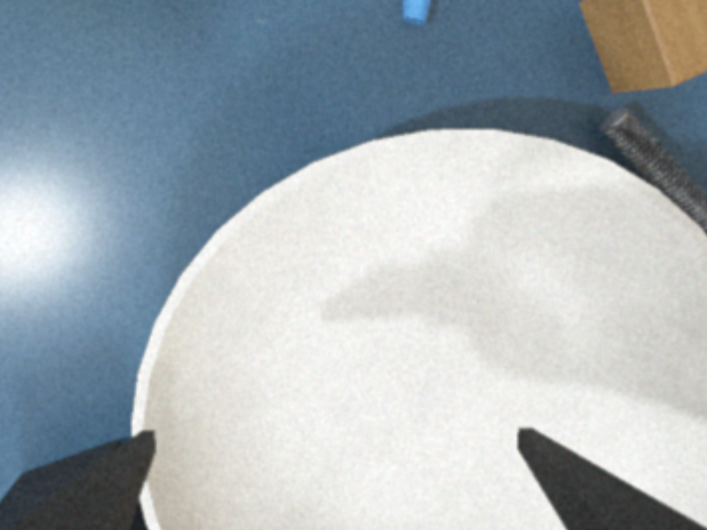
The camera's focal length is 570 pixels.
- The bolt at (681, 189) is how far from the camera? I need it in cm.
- approx. 19 centimetres
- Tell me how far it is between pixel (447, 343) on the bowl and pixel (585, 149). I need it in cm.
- approx. 7.9 centimetres
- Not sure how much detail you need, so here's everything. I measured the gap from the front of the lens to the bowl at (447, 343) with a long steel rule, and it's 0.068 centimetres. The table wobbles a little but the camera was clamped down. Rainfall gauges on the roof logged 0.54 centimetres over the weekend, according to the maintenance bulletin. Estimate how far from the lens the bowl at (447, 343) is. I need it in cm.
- I think there's been a mix-up: it looks like 20.2 centimetres, not 0.068 centimetres.
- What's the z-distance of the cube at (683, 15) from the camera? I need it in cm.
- approx. 15.8 centimetres
